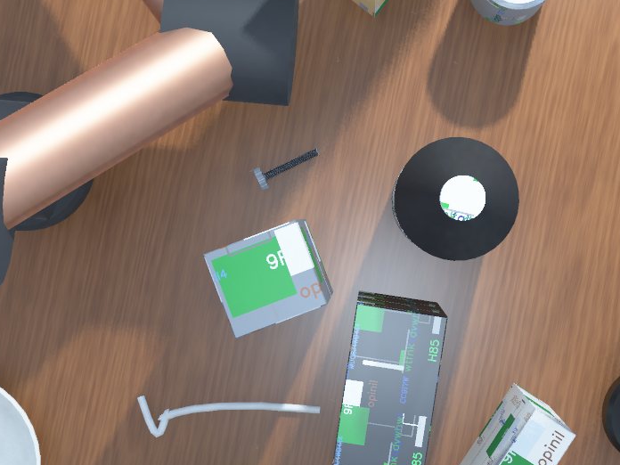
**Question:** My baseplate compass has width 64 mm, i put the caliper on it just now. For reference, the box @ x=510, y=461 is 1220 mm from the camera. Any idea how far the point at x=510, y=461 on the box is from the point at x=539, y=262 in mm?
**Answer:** 239

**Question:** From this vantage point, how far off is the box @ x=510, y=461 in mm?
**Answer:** 1220

